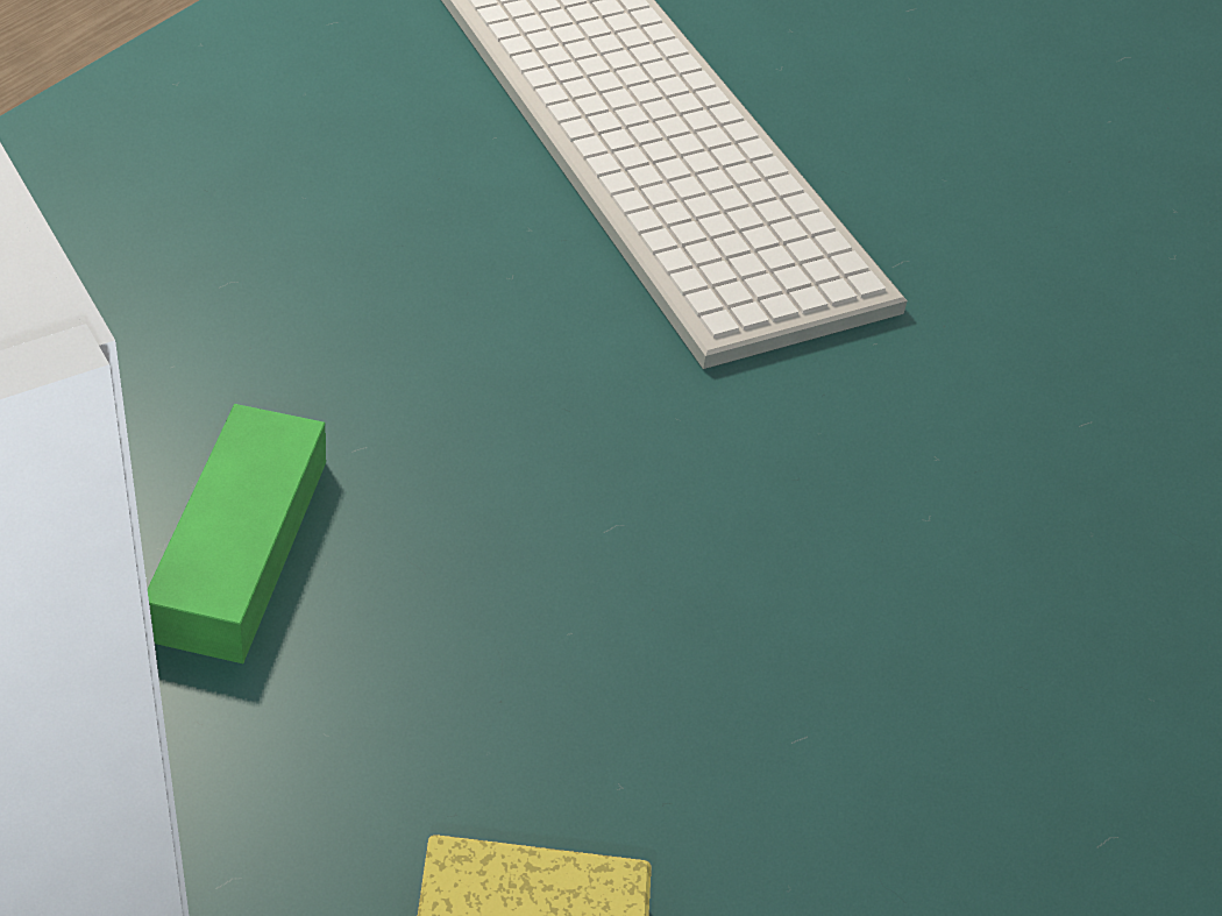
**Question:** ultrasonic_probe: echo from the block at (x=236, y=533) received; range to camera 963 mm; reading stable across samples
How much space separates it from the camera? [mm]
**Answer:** 963 mm

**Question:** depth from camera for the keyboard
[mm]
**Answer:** 1186 mm

